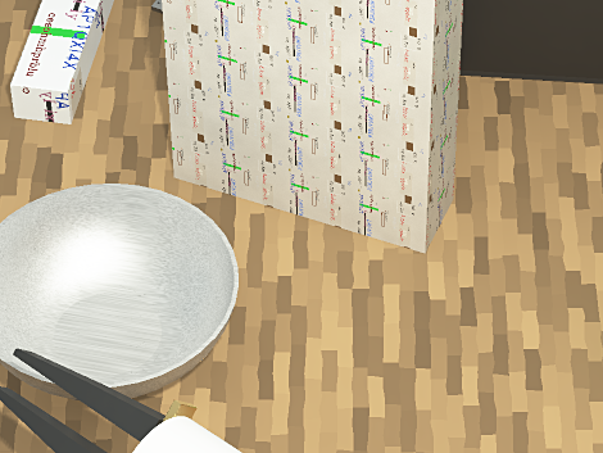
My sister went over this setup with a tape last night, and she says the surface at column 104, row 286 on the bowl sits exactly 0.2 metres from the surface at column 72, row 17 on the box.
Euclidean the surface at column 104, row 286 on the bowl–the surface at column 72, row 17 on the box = 0.2 metres.
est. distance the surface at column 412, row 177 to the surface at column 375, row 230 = 0.06 metres.
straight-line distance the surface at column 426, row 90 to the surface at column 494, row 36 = 0.16 metres.
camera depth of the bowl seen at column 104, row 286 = 1.39 metres.
